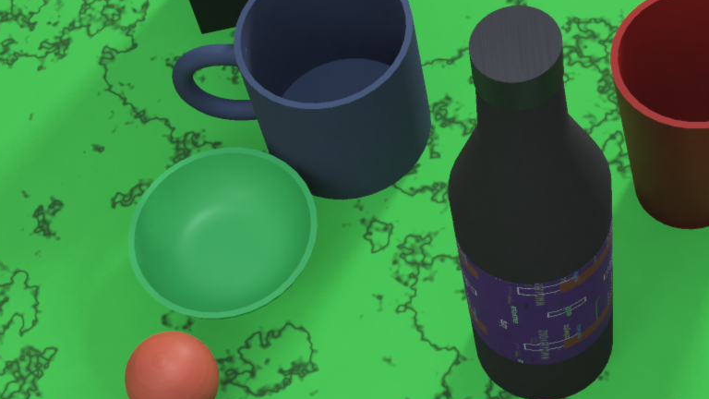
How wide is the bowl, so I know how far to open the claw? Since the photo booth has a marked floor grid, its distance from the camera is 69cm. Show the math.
Distance from the camera ≈ 69.0 cm (your figure)
Edges: (156, 299), (289, 166)
Size in pixels = √((289 − 156)² + (299 − 166)²) = 188 px
Focal length ≈ 1680 px
Real size = distance from the camera × size in pixels ÷ focal length = 69.0 × 188 ÷ 1680 = 7.7 cm
